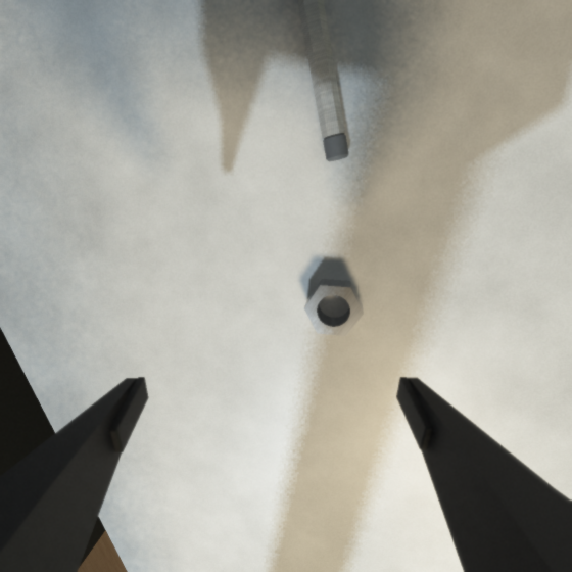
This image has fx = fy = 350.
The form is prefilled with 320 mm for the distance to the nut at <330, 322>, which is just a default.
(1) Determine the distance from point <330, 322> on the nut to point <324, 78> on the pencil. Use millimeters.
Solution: 113
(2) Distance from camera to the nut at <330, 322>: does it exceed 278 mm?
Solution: no
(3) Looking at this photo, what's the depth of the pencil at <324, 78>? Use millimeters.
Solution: 150
